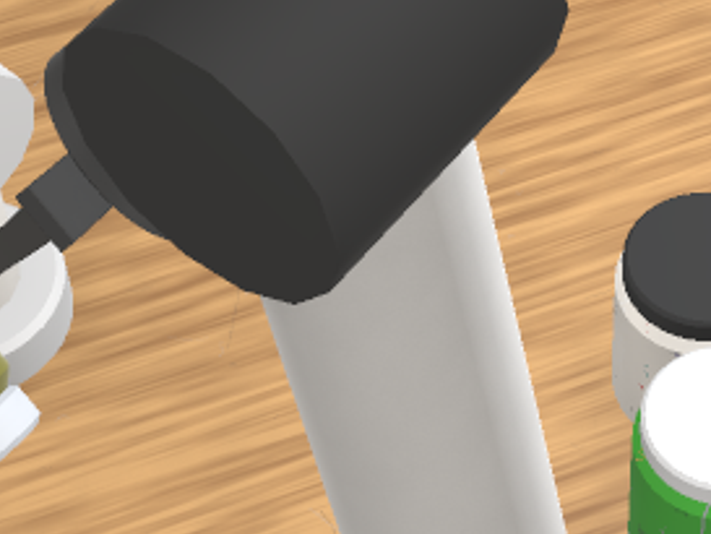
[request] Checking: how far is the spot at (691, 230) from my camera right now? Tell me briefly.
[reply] Depth: 1.171 metres.
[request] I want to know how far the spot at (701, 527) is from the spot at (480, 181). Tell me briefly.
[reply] 0.589 metres or so.
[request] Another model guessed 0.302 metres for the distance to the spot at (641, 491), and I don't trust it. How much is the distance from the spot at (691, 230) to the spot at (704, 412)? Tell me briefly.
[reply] Close to 0.102 metres.
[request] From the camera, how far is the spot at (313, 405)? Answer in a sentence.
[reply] It's roughly 0.574 metres from the lens.
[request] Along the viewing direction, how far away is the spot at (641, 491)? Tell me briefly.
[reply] Roughly 1.123 metres from the viewpoint.
